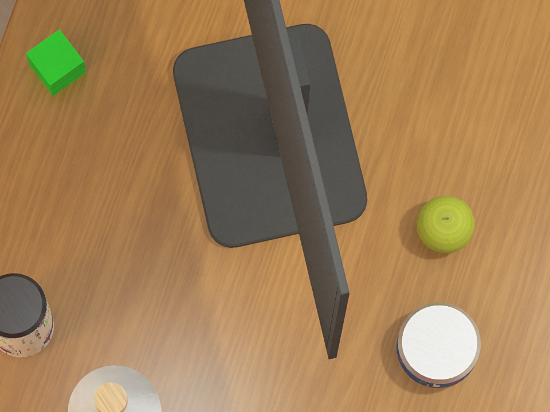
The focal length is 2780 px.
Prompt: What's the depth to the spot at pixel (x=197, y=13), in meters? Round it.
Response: ~3 m.

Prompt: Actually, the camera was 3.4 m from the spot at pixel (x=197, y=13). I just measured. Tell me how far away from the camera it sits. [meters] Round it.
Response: 3.4 m.

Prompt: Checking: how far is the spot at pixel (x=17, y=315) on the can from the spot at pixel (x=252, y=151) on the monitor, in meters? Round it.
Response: ~0.4 m.

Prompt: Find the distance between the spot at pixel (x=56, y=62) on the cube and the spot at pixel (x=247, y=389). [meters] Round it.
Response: ~0.5 m.

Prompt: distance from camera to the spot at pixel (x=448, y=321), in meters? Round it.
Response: ~3.3 m.

